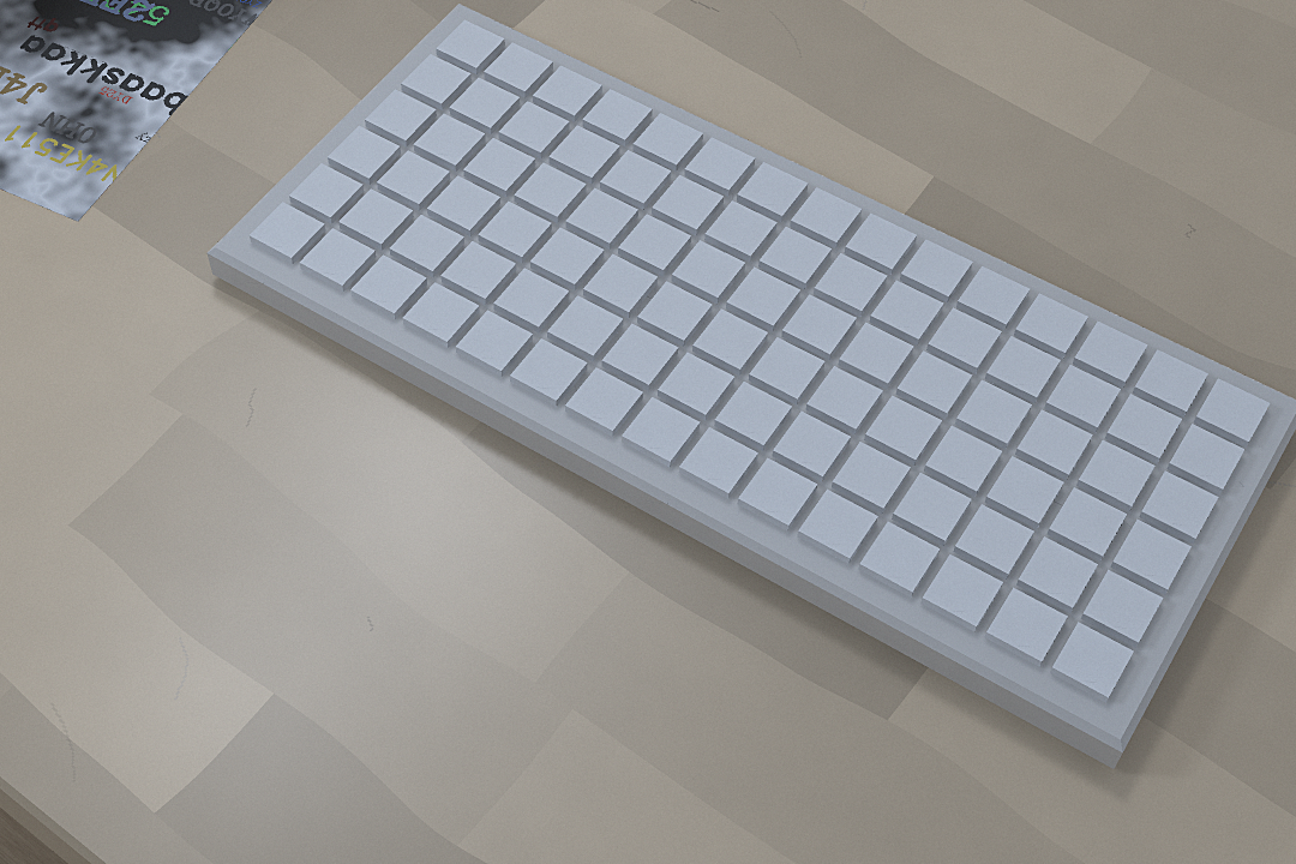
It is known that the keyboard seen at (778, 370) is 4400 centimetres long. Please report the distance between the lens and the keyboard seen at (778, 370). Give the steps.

4400 centimetres can't be right, so I'll go by the picture.
Real span ≈ 29.9 cm
Edge pixels: (340, 122), (1210, 587)
Span in pixels = √((1210 − 340)² + (587 − 122)²) = 986 px
Focal length ≈ 1890 px
Depth = focal length × real span / span in pixels = 1890 × 29.9 / 986 = 57.3 cm
